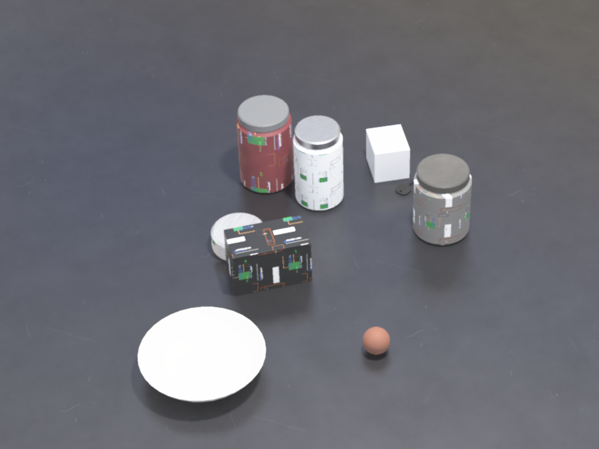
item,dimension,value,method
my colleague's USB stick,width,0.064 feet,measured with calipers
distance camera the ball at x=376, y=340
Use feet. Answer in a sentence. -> I'd estimate 7.2 feet.
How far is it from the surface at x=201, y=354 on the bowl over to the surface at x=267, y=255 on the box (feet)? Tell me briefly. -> Roughly 0.6 feet.
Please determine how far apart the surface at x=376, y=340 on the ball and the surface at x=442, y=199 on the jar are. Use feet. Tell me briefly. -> roughly 0.9 feet
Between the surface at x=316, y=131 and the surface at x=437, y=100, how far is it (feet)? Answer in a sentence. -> I get 1.2 feet.
